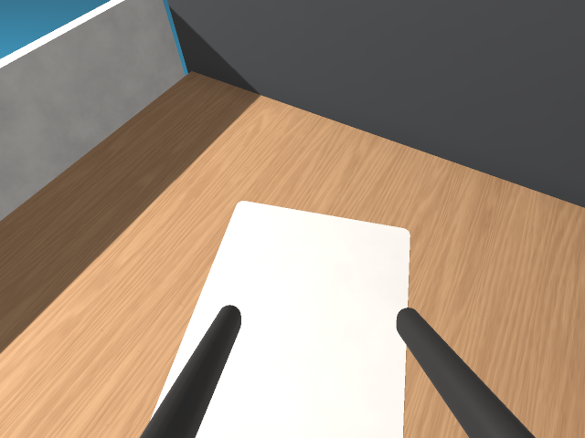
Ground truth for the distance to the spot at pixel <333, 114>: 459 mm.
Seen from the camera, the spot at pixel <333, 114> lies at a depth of 459 mm.
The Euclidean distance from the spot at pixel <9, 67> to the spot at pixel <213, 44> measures 235 mm.
